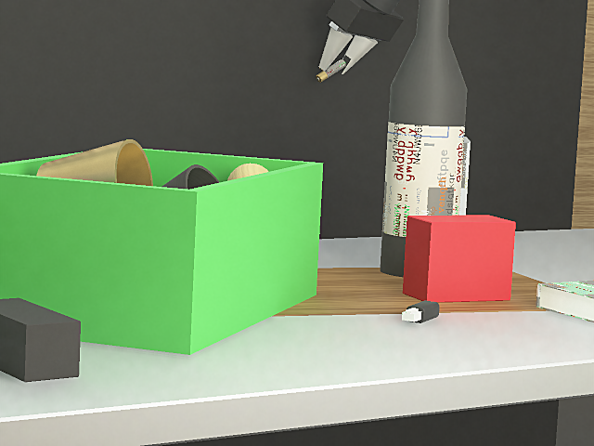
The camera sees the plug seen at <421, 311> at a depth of 1355mm.
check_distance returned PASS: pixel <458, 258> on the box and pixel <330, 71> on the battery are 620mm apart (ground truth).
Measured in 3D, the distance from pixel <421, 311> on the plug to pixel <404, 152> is 266mm.
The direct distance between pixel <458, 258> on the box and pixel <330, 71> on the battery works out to 620mm.
